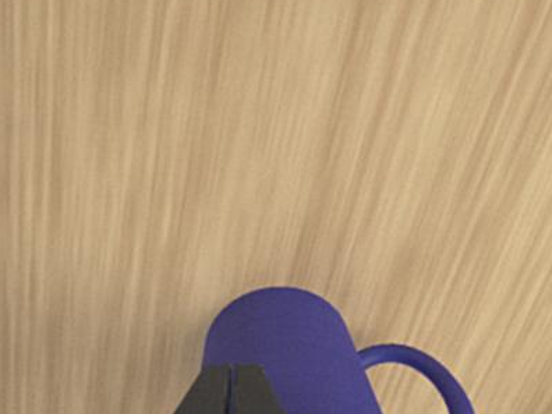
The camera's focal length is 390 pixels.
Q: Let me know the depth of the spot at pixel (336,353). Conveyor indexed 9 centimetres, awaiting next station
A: roughly 17.2 centimetres
